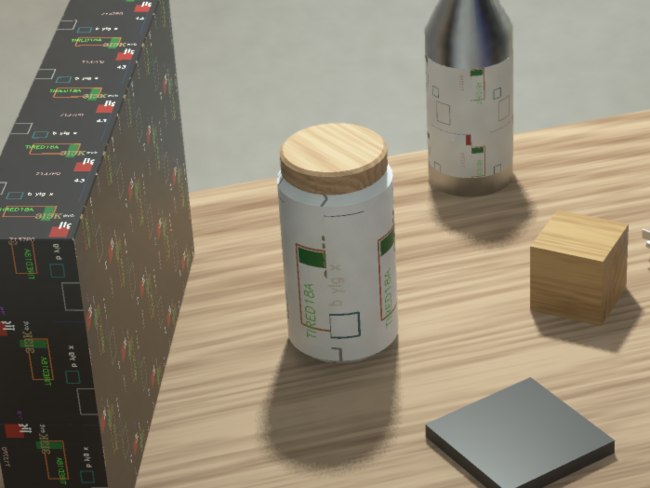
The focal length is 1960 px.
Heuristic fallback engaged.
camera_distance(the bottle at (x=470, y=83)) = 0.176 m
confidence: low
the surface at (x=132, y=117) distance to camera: 1.084 m
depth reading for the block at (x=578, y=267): 1.186 m
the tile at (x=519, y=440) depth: 1.093 m
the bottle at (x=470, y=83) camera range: 1.295 m
